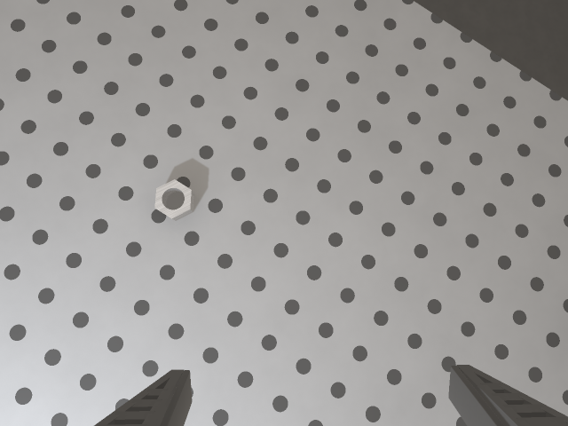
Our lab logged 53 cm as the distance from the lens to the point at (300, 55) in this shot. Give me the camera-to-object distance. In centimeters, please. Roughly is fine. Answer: 53 cm
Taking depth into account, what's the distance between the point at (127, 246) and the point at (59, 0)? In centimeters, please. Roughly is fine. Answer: ~37 cm
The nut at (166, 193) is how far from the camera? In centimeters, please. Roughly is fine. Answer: ~47 cm
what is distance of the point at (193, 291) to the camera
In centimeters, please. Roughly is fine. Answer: ~47 cm
